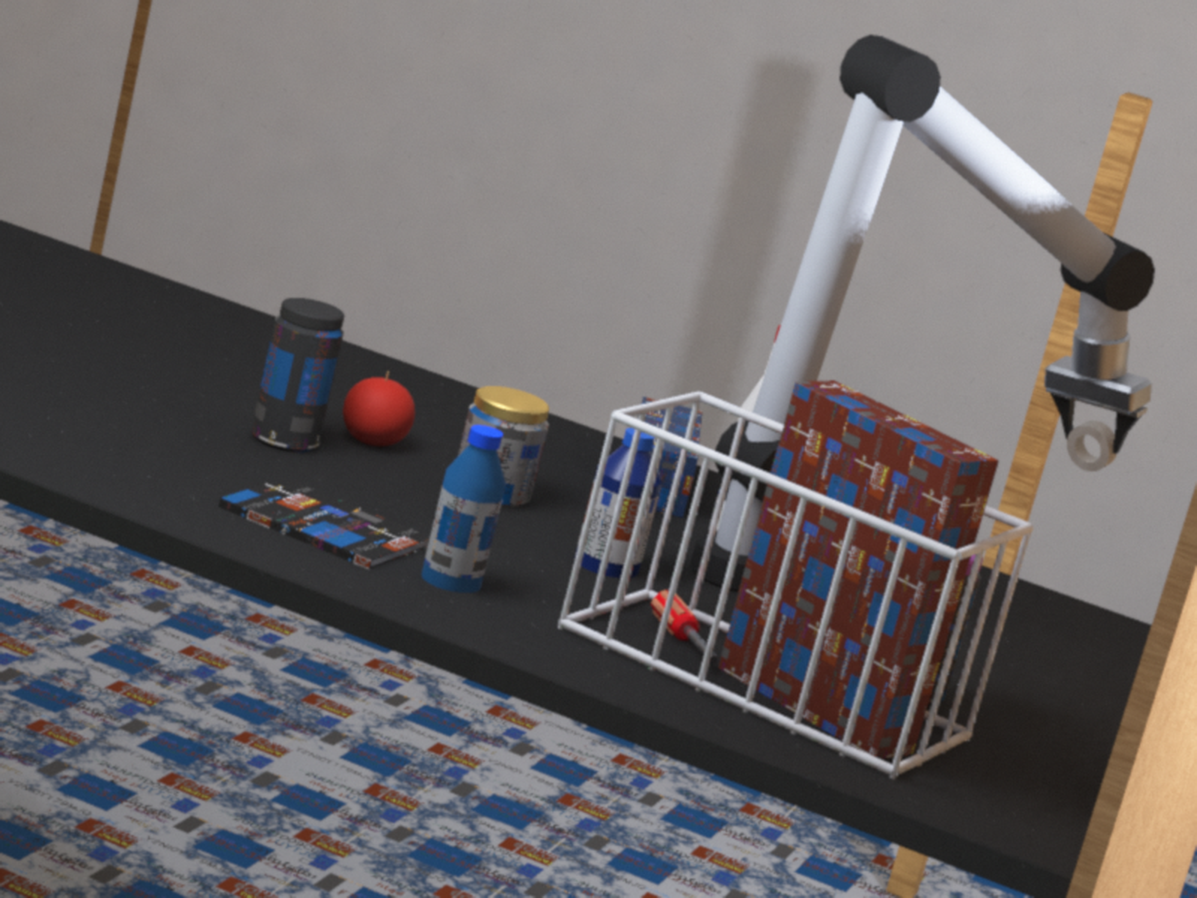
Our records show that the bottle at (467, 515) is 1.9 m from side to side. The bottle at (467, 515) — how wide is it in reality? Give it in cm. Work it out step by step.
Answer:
1.9 m can't be right, so I'll go by the picture.
Depth ≈ 283.0 cm
Edge pixels: (438, 501), (497, 515)
Size in pixels = √((497 - 438)² + (515 - 501)²) = 61 px
Focal length ≈ 3040 px
Actual size = depth × size in pixels / focal length = 283.0 × 61 / 3040 = 5.7 cm
